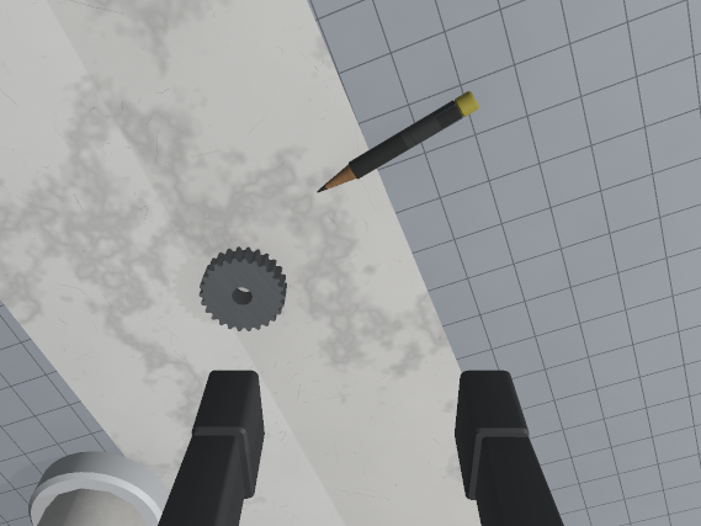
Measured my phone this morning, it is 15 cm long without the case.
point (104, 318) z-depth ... 35.8 cm
